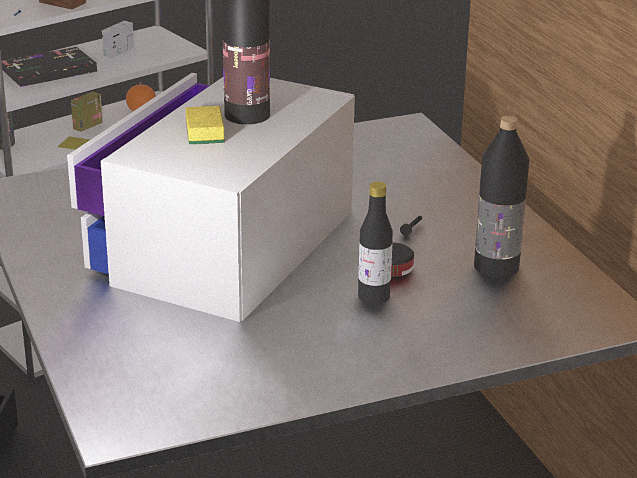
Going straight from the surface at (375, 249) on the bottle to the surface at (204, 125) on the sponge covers 1.3 feet.
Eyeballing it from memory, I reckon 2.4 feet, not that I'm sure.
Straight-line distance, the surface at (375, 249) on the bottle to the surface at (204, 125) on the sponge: 1.3 feet.
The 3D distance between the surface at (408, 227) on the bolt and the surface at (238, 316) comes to 1.5 feet.
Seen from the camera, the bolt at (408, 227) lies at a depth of 9.1 feet.
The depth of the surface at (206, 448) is 7.2 feet.
